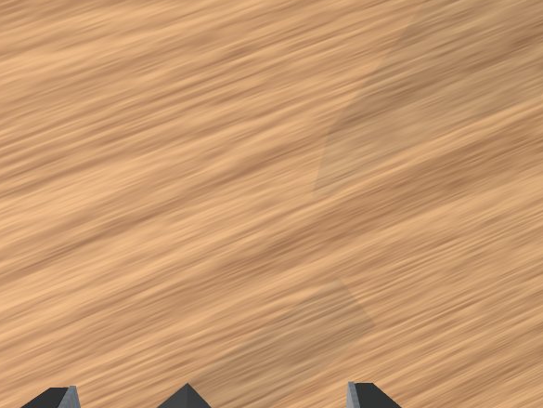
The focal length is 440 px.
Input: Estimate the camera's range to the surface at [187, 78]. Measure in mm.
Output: 146 millimeters.
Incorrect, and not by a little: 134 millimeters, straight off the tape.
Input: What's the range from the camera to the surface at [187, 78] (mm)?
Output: 134 millimeters.
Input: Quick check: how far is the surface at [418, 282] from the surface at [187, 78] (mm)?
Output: 105 millimeters.
